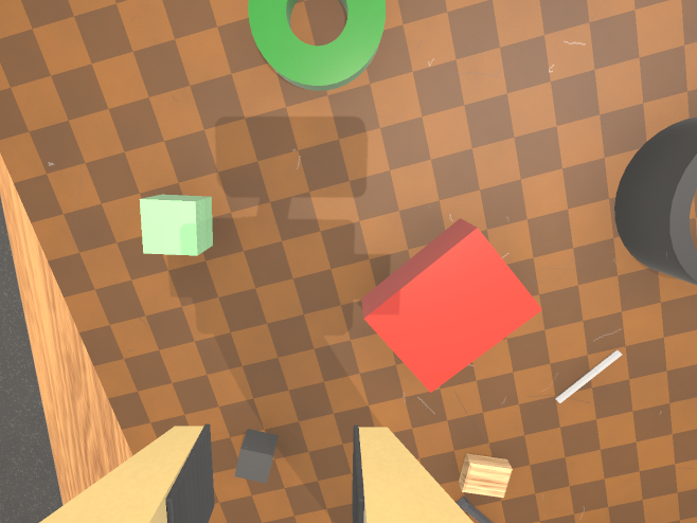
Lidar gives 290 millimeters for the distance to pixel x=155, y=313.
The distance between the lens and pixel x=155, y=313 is 290 millimeters.
